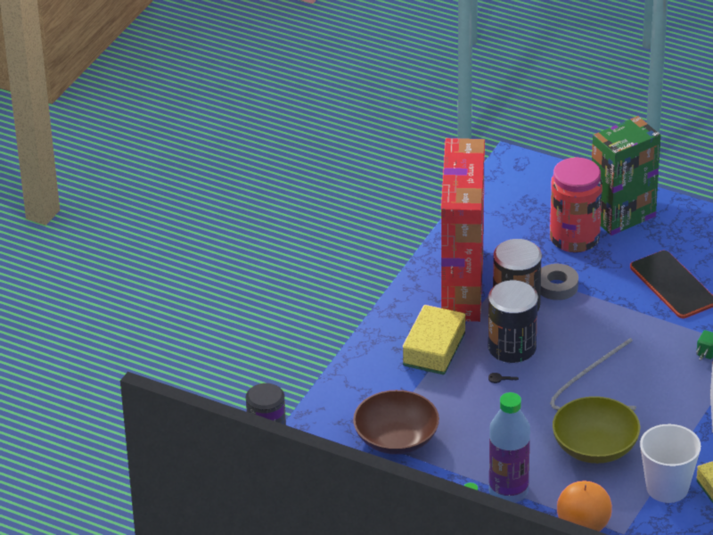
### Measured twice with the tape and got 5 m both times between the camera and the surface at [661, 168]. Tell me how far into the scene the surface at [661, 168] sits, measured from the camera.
Depth: 5 m.

